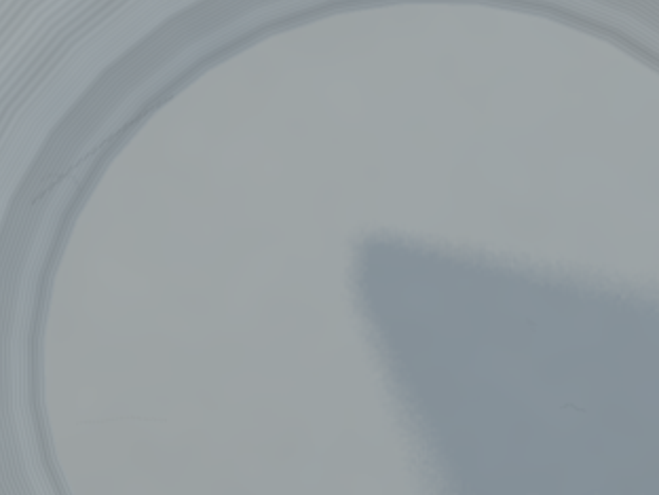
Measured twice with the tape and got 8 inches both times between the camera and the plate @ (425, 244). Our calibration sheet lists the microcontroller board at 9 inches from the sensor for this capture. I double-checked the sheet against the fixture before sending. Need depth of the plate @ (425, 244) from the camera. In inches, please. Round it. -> 8
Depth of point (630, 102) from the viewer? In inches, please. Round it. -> 8
